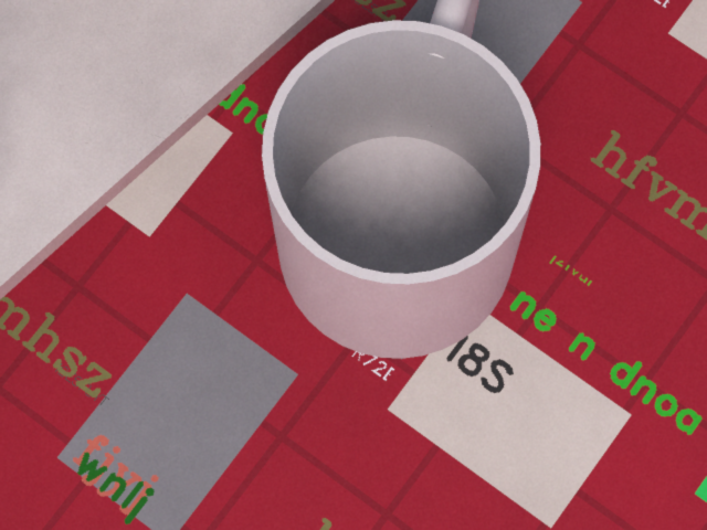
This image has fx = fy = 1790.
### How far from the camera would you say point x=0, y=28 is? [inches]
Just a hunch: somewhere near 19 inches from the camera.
23.9 inches

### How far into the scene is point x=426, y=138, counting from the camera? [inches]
23.6 inches

